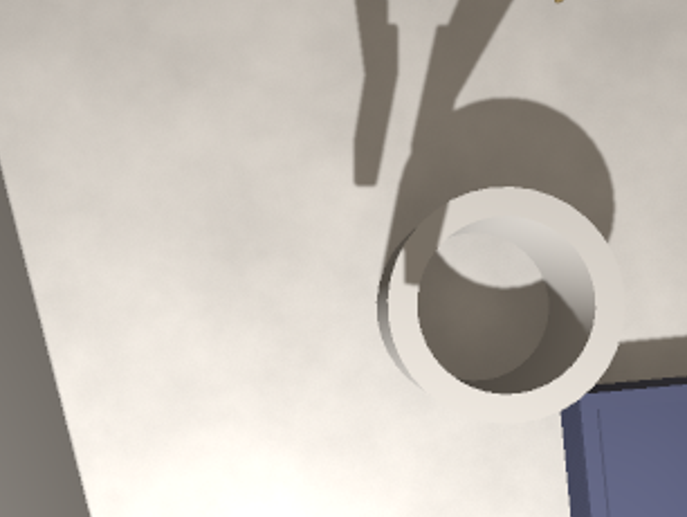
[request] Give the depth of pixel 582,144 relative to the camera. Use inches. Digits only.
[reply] 12
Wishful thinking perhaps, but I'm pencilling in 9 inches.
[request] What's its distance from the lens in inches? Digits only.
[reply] 12
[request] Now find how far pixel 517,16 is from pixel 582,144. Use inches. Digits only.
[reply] 3
